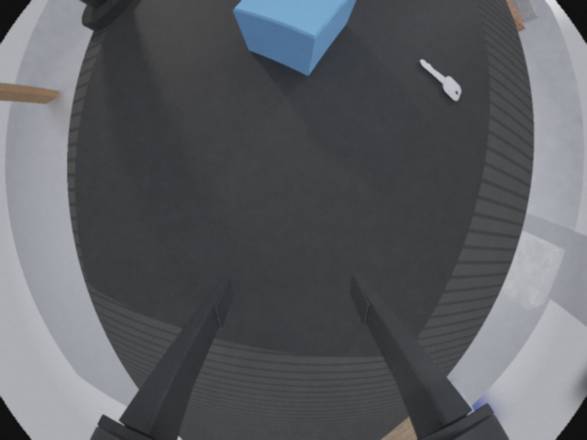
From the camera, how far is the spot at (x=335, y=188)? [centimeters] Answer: 14.7
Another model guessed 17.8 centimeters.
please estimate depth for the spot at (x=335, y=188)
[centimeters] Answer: 14.7
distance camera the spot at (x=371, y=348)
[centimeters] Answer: 19
